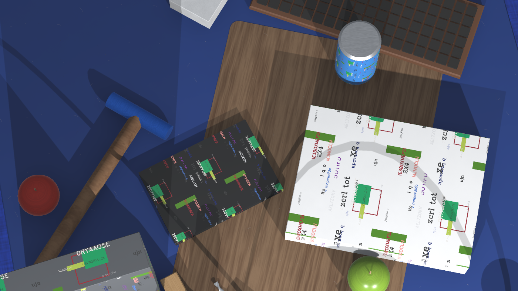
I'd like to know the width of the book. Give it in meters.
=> 0.13 m.
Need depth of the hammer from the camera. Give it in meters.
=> 2.21 m.
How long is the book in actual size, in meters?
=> 0.19 m.
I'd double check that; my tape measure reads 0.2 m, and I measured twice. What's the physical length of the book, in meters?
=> 0.2 m.
